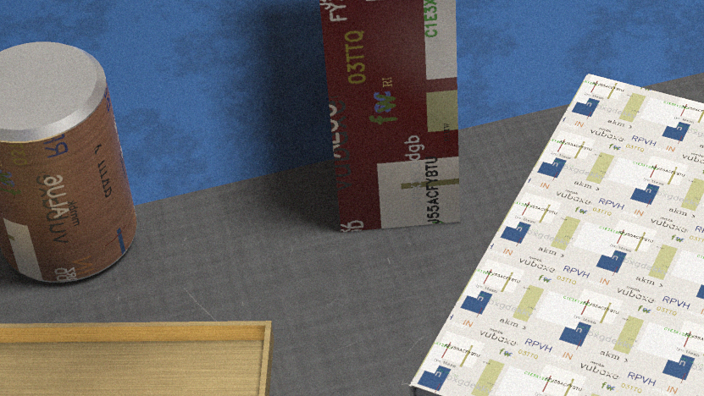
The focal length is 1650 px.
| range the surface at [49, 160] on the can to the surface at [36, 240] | 58 mm |
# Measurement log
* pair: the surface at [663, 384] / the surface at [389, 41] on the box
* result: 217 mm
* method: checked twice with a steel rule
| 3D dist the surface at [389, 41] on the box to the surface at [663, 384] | 217 mm |
